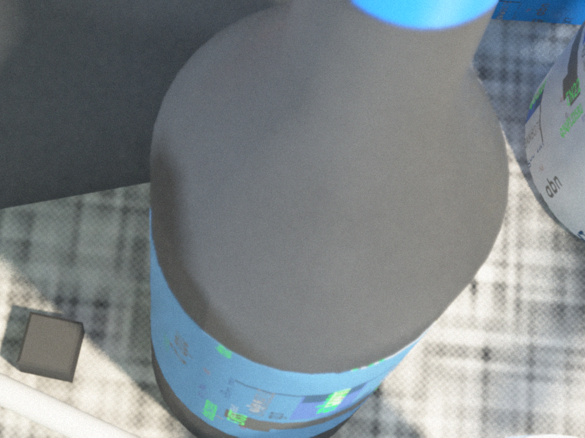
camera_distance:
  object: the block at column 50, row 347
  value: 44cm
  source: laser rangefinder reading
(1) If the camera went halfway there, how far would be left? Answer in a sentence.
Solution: That would be 22cm.
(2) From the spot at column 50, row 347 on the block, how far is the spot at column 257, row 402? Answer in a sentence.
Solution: In the real scene, the spot at column 50, row 347 on the block and the spot at column 257, row 402 are separated by 11.2cm, point to point.
